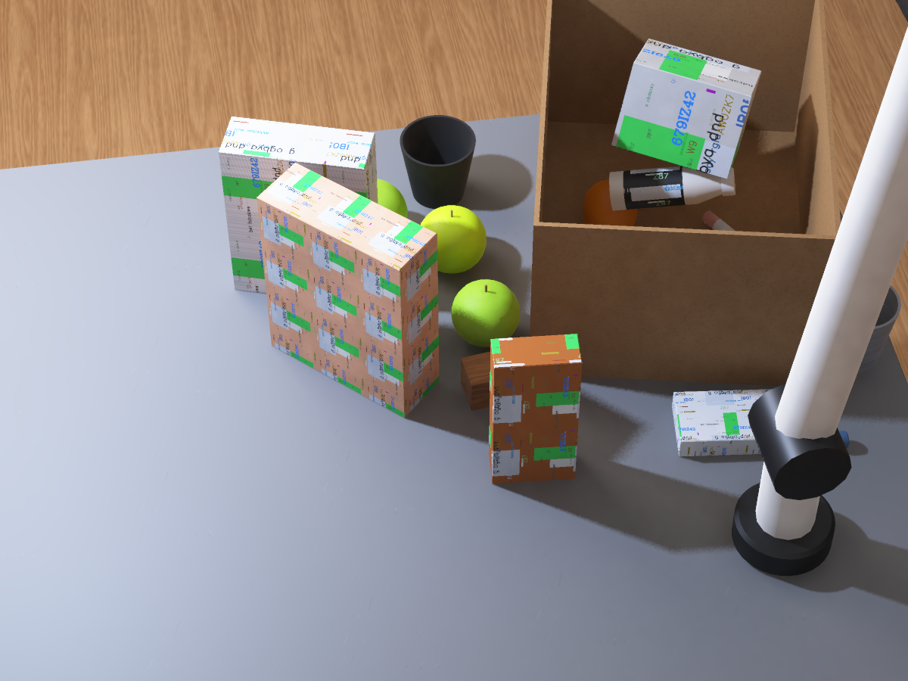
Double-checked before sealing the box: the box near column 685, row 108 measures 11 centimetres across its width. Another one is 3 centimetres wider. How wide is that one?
14 centimetres
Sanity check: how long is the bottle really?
~11 centimetres
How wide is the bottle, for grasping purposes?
~3 centimetres
